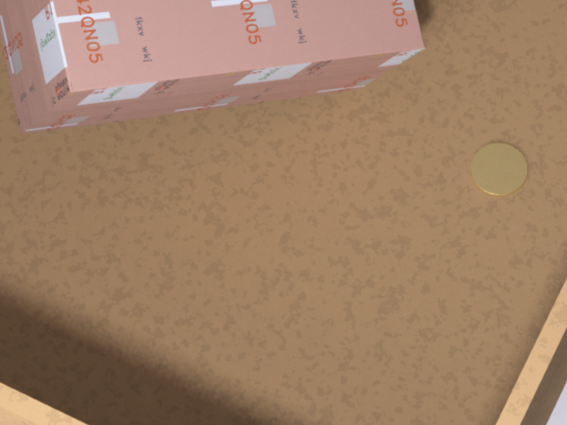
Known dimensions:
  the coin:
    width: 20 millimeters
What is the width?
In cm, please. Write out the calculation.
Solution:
True span ≈ 2.0 cm (from the question)
No estimate is needed, so the answer is 2.0 cm.
